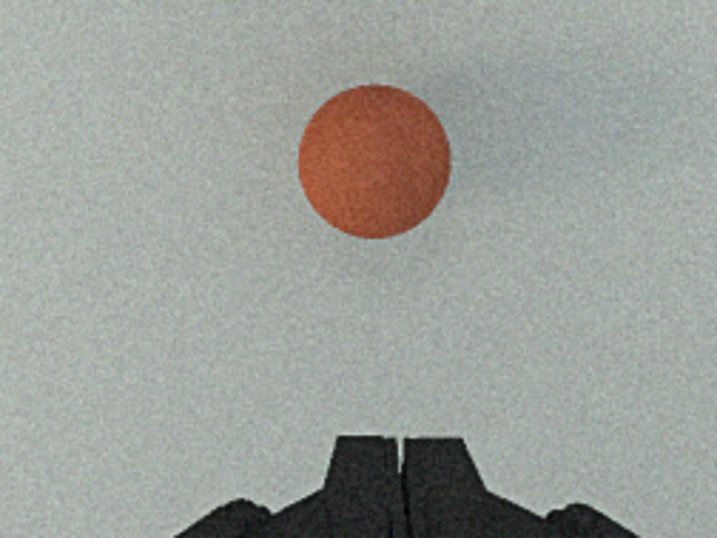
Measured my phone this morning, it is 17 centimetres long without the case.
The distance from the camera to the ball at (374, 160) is 25 centimetres.
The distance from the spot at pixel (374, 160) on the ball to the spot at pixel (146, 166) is 8 centimetres.
